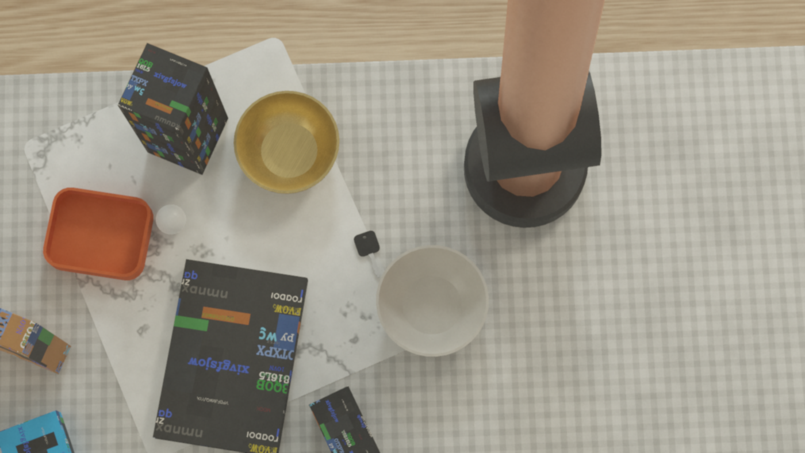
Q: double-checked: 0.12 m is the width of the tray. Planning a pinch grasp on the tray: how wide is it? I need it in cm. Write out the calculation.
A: Actual size ≈ 12.0 cm (your figure)
There's nothing to calculate: the width is 12.0 cm.
